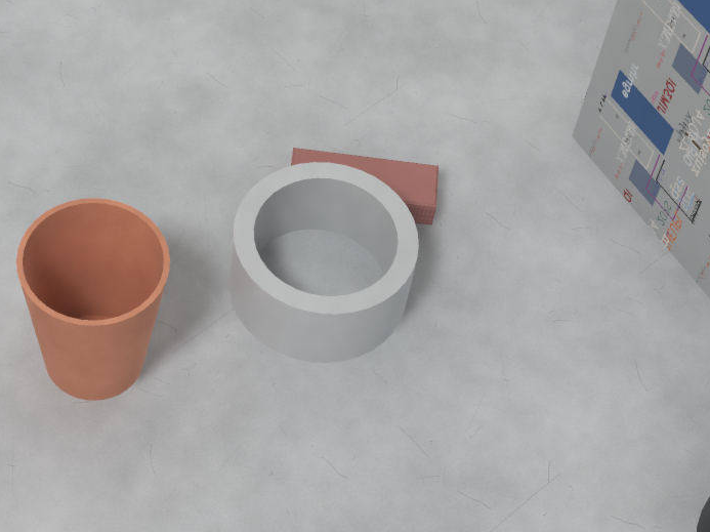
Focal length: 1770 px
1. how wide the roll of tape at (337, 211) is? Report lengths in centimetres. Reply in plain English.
Roughly 9.4 centimeters.
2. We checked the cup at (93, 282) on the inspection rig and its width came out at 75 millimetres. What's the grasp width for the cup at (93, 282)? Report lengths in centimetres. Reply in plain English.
7.5 centimeters
